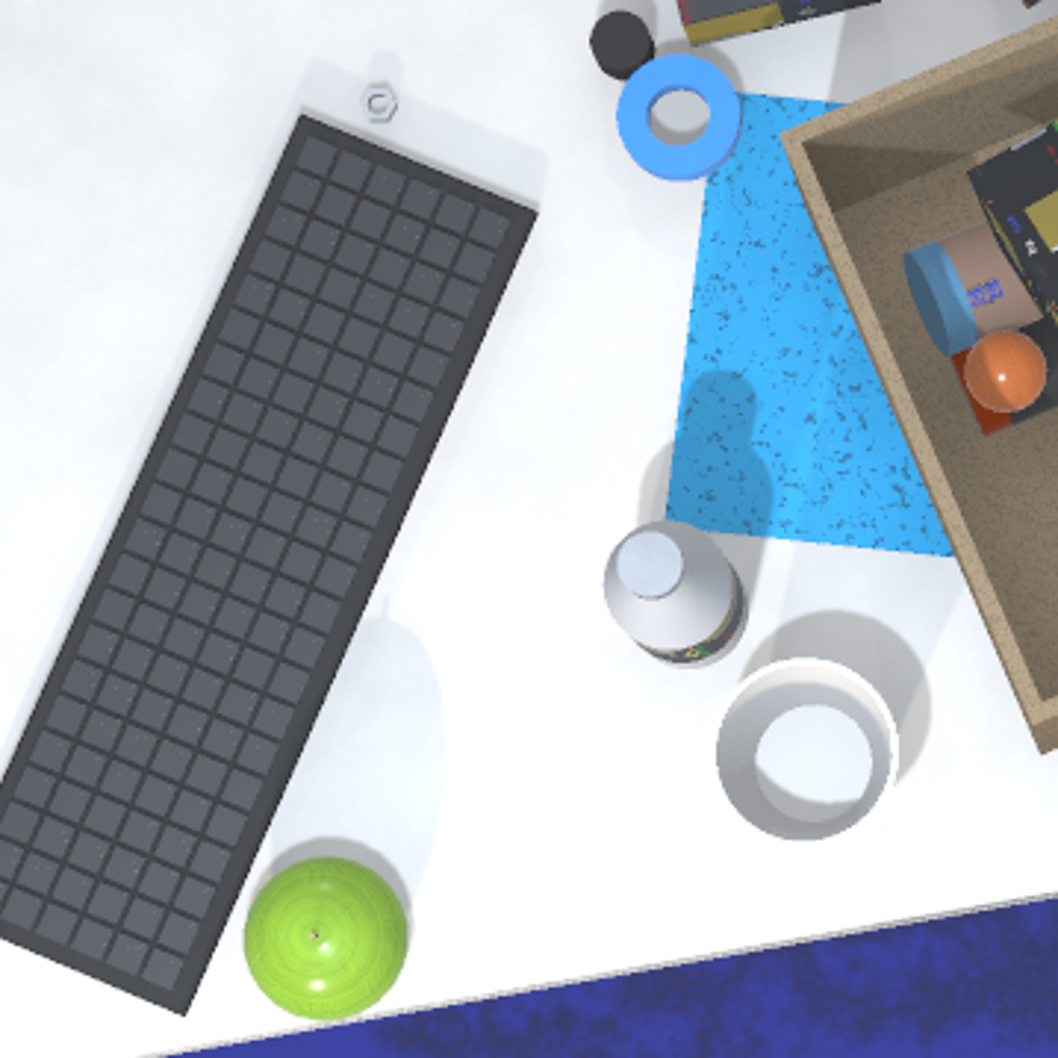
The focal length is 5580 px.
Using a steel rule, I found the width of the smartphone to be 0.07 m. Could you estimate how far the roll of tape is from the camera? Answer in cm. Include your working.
True span ~ 5.9 cm
Opposite edges: (624, 136), (736, 99)
Apparent span = sqrt((736 - 624)**2 + (136 - 99)**2) = 118 px
Depth = focal length * true span / apparent span = 5580 * 5.9 / 118 = 279.0 cm
